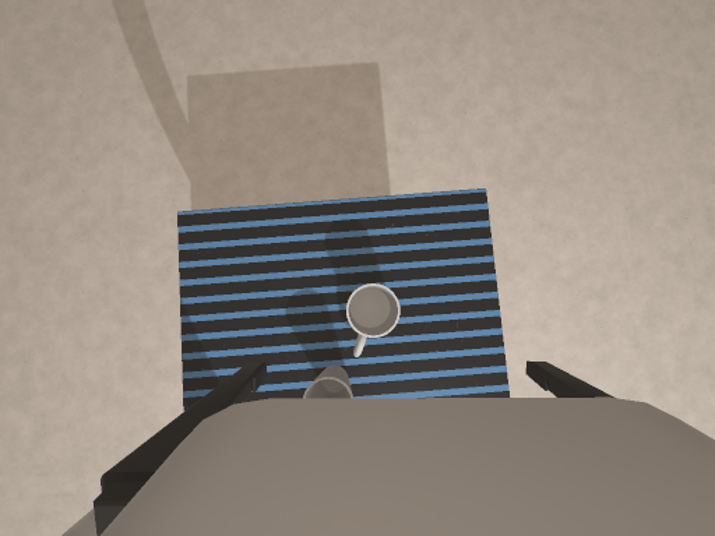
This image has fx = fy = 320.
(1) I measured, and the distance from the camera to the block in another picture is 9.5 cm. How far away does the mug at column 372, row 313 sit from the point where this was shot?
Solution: Approximately 52.4 cm.
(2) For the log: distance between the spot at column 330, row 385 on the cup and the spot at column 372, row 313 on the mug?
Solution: My estimate is 13.4 cm.
